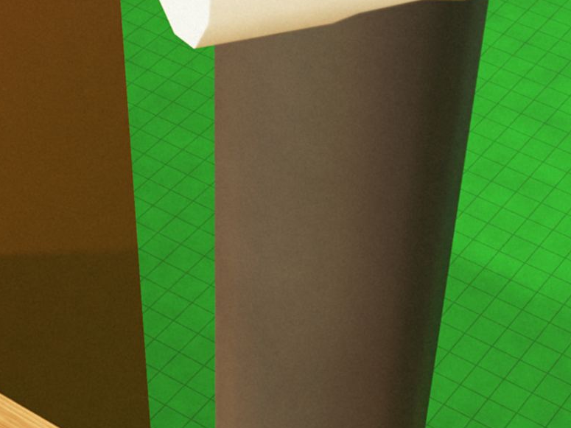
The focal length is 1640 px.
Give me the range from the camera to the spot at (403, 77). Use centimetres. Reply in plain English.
Measured from the camera, the spot at (403, 77) is 40.5 cm away.

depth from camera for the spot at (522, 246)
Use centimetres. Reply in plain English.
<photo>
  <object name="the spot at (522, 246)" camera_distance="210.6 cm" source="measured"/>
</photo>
The spot at (522, 246) is at a depth of 210.6 cm.

